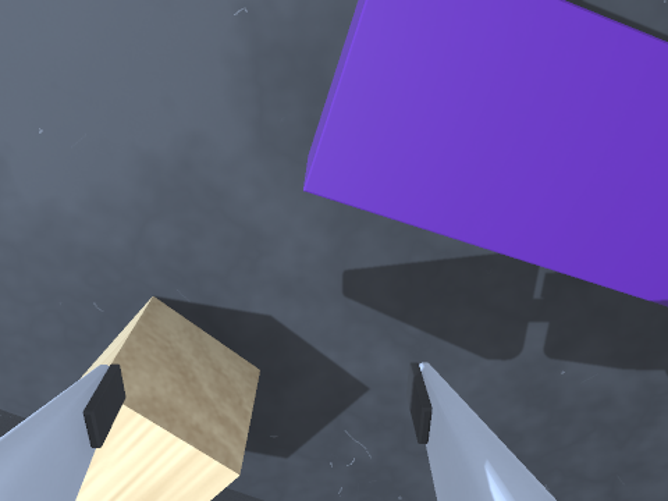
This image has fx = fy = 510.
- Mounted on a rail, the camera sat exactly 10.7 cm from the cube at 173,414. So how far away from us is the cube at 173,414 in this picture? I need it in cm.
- Based on your figure, 10.7 cm.
